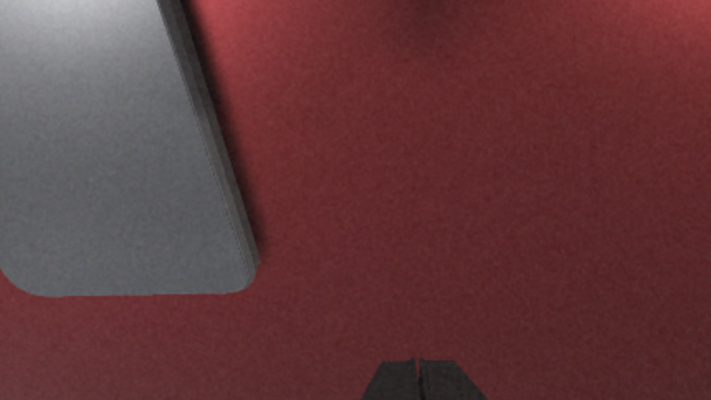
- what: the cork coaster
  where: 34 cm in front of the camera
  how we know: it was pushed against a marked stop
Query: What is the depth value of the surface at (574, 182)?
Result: ~16.5 cm
